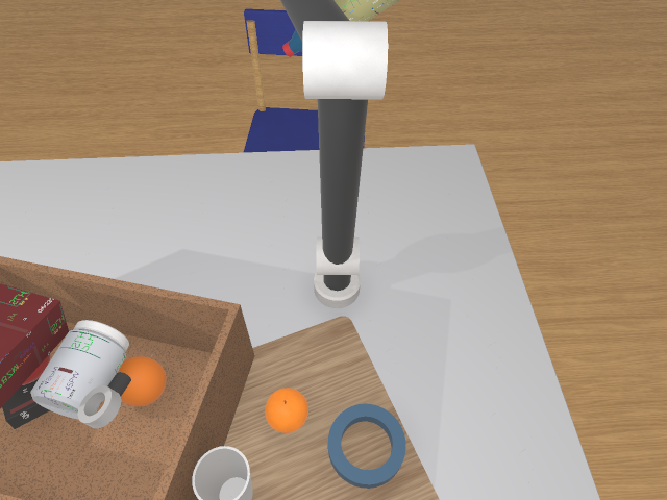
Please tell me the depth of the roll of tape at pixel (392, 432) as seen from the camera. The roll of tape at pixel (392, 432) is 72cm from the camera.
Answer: 72cm
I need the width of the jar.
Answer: roughly 8.3cm
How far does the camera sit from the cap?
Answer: roughly 68.3cm
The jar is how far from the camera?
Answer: roughly 65.6cm
